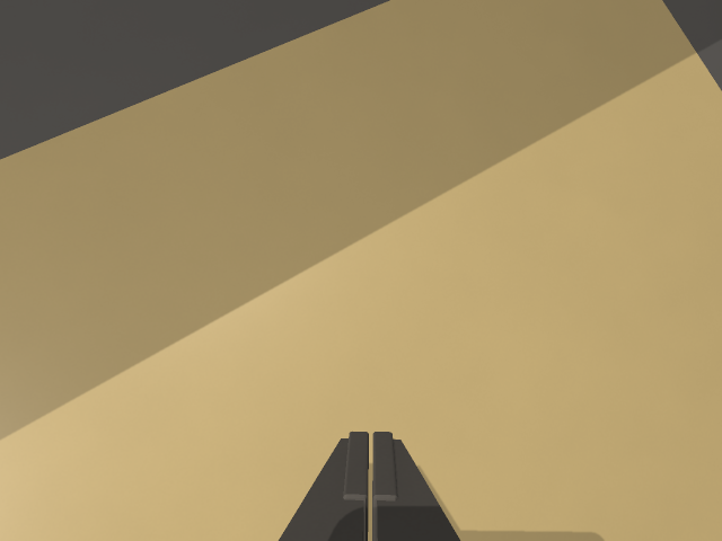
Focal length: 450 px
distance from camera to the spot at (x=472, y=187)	17cm
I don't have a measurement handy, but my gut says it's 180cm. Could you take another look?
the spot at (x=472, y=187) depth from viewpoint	17cm
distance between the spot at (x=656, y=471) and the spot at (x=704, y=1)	20cm
